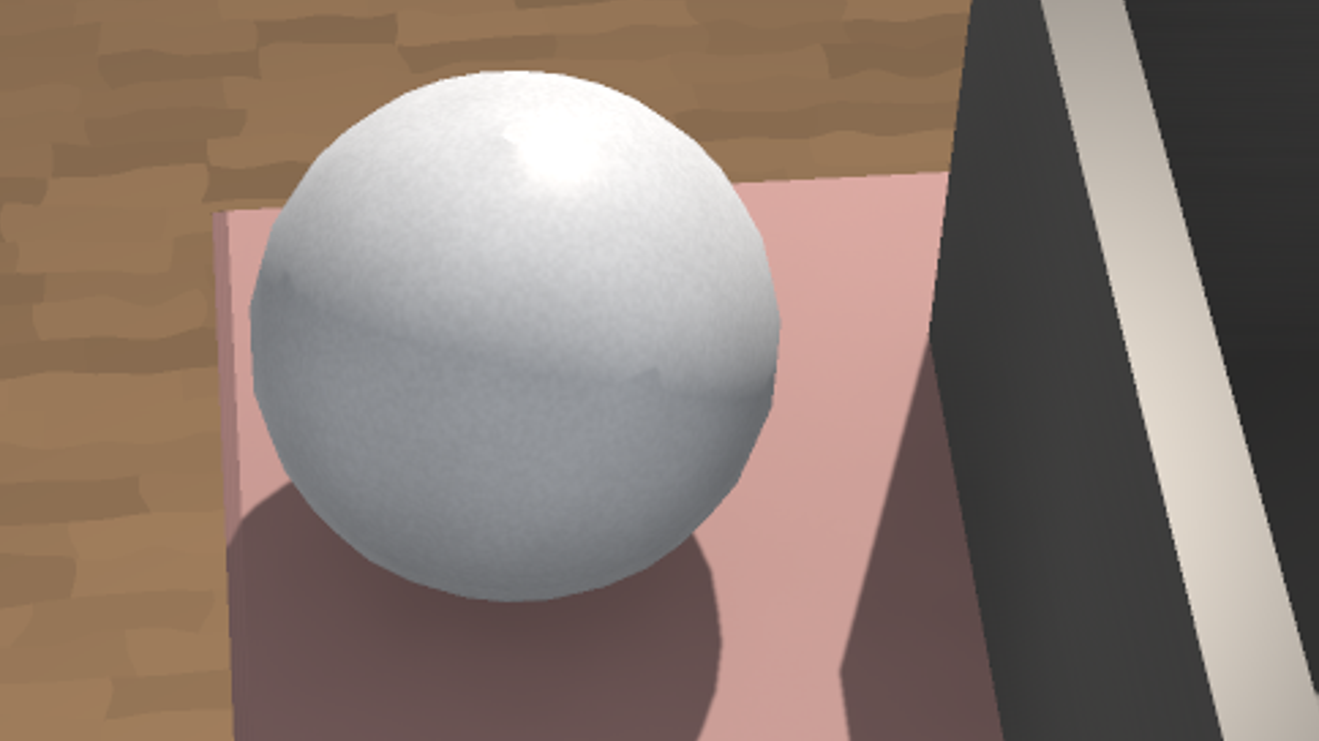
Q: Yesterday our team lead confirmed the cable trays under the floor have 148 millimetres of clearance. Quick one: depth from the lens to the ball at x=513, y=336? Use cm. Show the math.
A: Actual size: about 5.5 cm
Edges: (252, 336), (778, 336)
Size in the image = 778 - 252 = 526 px
Focal length: about 3390 px
Distance = focal length * actual size / size in the image = 3390 * 5.5 / 526 = 35.4 cm
